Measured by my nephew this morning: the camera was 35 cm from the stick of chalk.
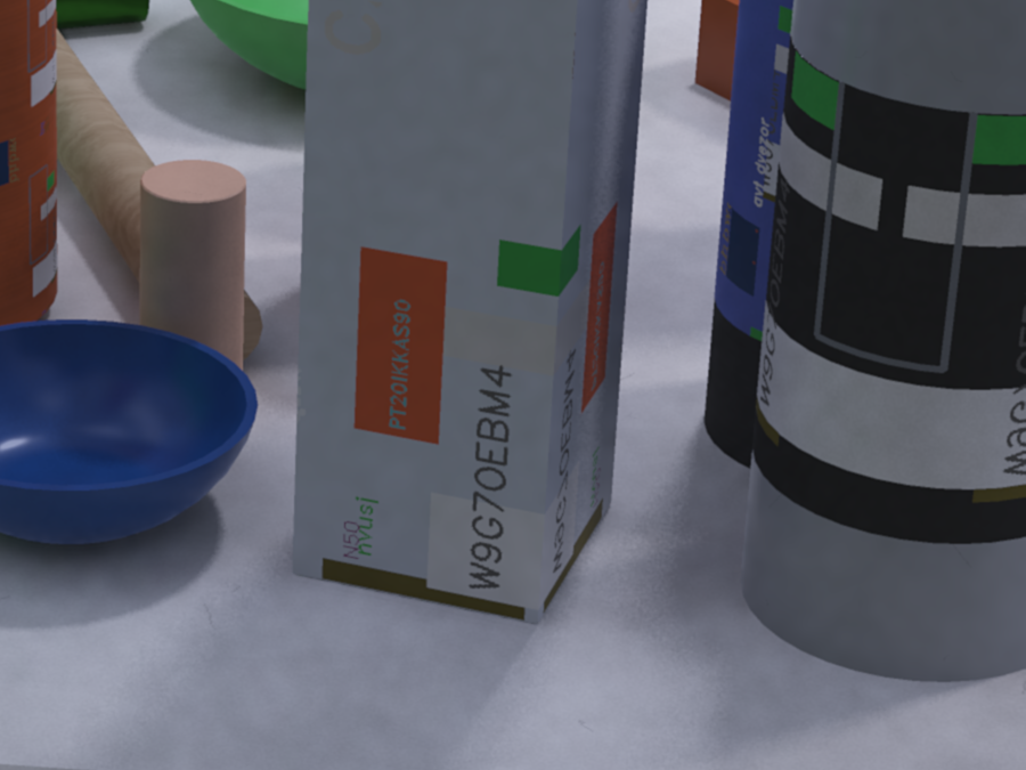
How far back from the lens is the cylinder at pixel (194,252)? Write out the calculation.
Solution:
Real size ≈ 2.9 cm
Edges: (141, 264), (244, 265)
Apparent size = √((244 − 141)² + (265 − 264)²) = 103 px
Focal length ≈ 3530 px
Depth = focal length × real size ÷ apparent size = 3530 × 2.9 ÷ 103 = 99.4 cm
